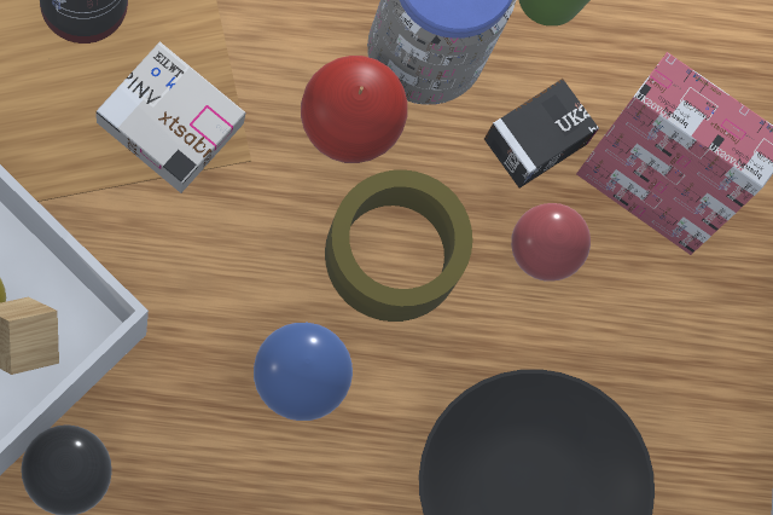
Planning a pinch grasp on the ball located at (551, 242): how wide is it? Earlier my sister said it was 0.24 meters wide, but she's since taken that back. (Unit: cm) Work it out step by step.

Depth ≈ 148.1 cm
Opposite edges: (511, 242), (590, 242)
Size in pixels = 590 - 511 = 79 px
Focal length ≈ 2060 px
True size = depth × size in pixels / focal length = 148.1 × 79 / 2060 = 5.7 cm
